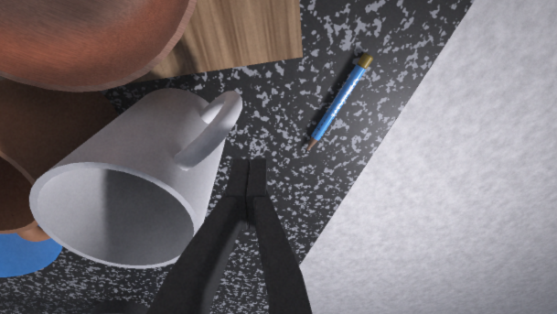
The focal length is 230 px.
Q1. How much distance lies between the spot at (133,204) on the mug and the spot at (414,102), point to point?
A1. 53.4in

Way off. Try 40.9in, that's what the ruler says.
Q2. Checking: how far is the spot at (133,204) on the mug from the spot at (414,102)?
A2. 40.9in

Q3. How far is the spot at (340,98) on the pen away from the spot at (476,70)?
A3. 41.3in

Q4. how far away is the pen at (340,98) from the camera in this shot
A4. 5.3in

